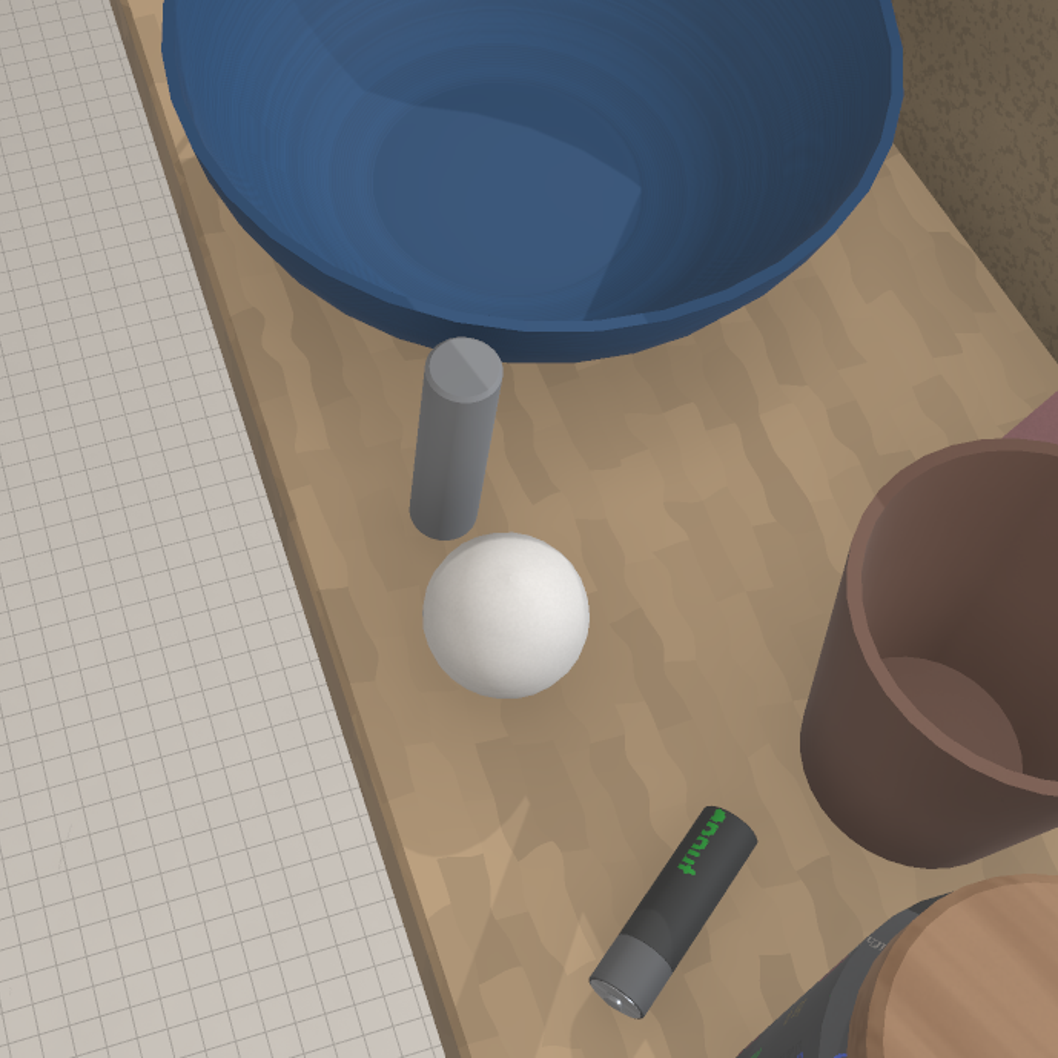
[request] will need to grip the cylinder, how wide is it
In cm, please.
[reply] approx. 1.7 cm
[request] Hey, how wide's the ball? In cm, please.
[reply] approx. 3.9 cm
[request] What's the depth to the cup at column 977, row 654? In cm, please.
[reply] approx. 41.6 cm
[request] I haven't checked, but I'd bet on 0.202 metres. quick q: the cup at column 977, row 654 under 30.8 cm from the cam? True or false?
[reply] false
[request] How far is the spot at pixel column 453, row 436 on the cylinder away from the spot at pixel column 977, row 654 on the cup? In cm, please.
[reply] approx. 14 cm
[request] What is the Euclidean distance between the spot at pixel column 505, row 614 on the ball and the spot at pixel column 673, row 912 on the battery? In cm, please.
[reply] approx. 7.6 cm
